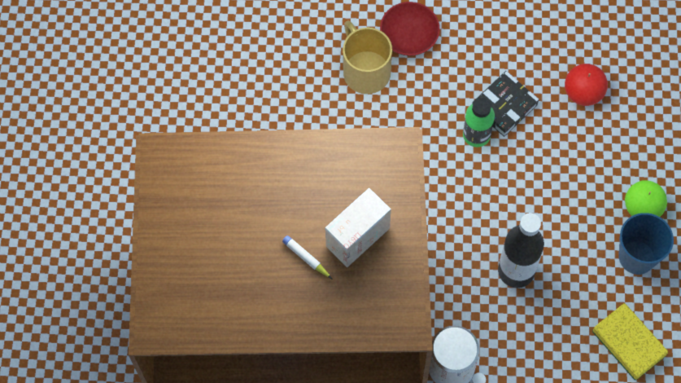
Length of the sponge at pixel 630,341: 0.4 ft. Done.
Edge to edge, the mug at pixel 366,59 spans 0.3 ft.
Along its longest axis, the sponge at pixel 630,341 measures 0.4 ft.
